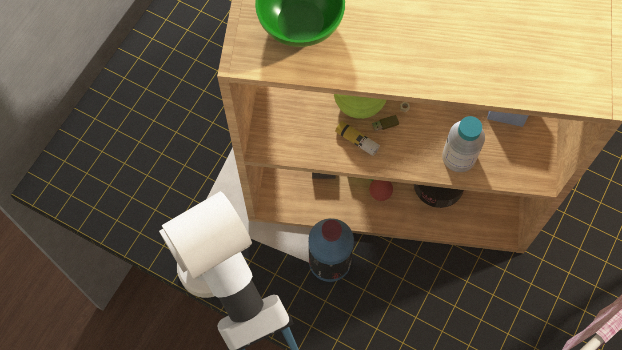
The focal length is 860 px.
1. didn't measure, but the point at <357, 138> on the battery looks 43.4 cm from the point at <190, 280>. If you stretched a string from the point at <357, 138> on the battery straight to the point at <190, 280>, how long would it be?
38 cm.
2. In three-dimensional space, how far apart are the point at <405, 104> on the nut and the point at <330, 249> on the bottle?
24.5 cm.
